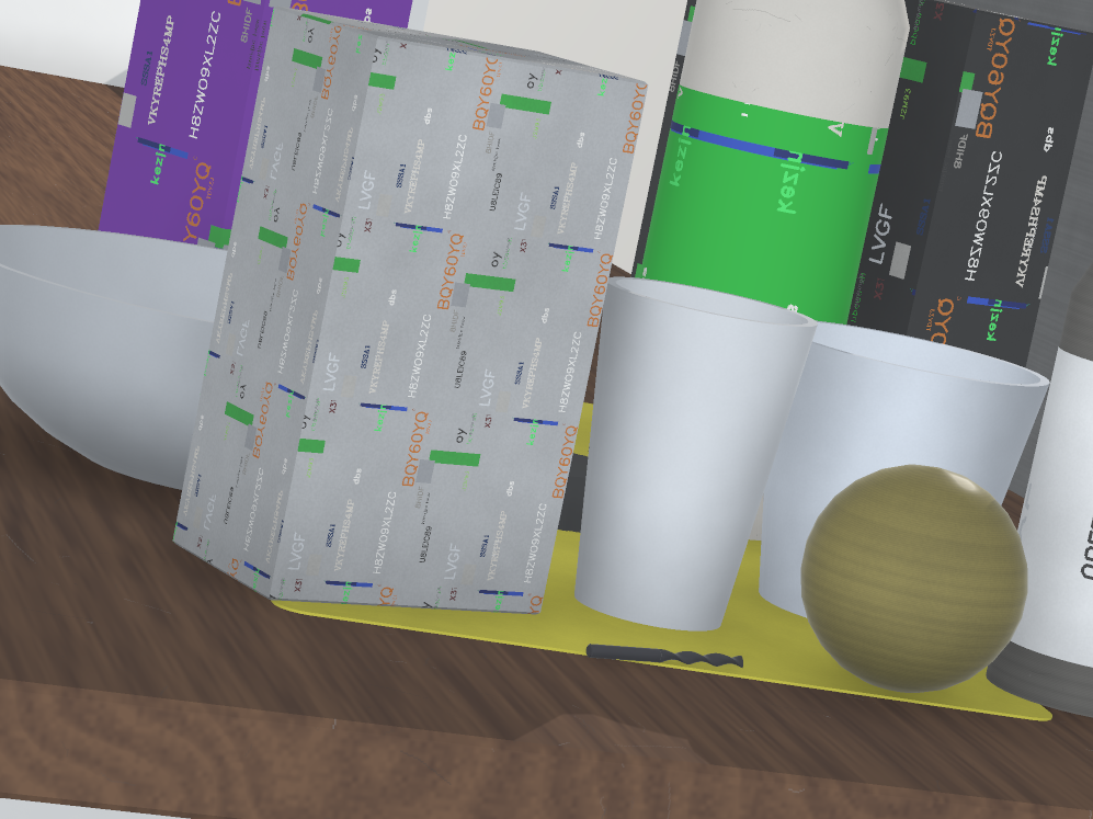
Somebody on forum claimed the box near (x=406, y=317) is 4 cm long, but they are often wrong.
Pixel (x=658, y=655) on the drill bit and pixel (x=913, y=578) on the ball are 7.6 cm apart.
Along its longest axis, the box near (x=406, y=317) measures 16.2 cm.
